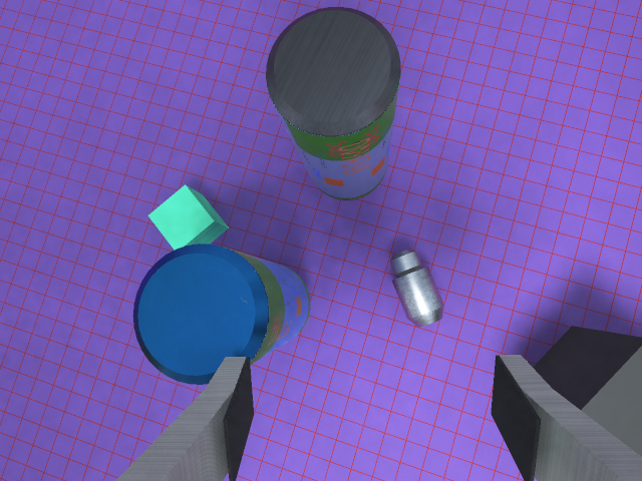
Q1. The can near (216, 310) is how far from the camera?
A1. 0.17 m

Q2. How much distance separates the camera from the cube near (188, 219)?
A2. 0.28 m

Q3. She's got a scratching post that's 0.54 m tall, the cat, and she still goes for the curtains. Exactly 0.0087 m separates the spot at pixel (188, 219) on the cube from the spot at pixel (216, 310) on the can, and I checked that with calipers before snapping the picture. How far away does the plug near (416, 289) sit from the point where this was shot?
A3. 0.27 m

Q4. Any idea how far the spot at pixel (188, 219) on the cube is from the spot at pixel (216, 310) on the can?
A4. That 0.0087 m doesn't fit this picture. I'd estimate 0.13 m.

